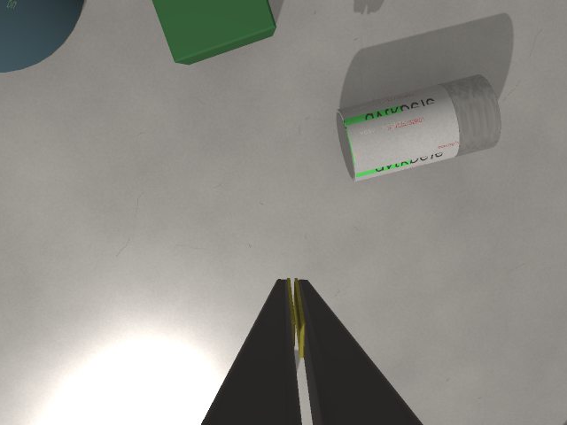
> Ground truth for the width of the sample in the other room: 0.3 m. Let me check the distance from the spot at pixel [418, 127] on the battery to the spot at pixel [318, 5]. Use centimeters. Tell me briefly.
5.7 cm or so.
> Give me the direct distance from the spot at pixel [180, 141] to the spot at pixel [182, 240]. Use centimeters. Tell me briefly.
3.8 cm or so.
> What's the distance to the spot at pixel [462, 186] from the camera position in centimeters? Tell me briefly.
Looks like 20.9 cm.
